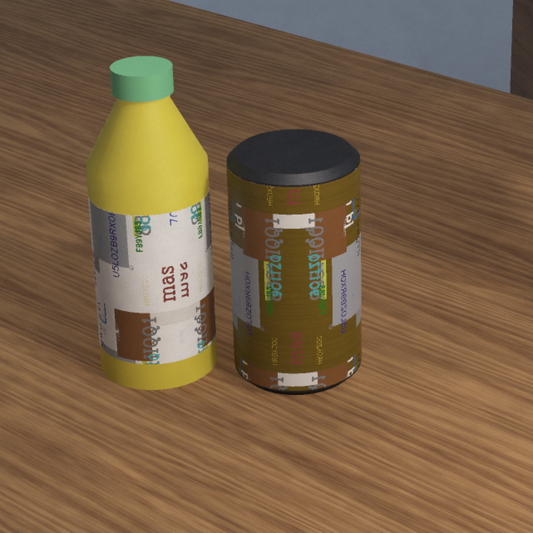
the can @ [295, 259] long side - 13.4 centimeters
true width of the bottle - 5.9 centimeters
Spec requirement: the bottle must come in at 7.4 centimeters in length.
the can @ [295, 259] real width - 6.4 centimeters
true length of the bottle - 17 centimeters
